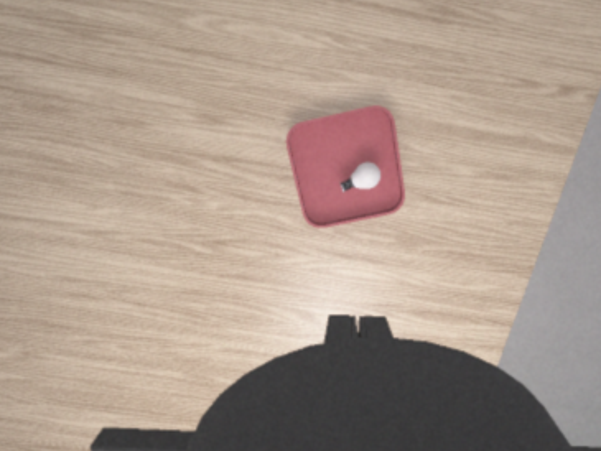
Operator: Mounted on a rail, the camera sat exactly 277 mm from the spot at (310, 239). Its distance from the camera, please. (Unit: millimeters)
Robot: 277
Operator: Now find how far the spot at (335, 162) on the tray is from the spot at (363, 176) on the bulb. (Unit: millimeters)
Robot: 25
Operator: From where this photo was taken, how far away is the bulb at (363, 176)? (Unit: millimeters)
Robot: 244
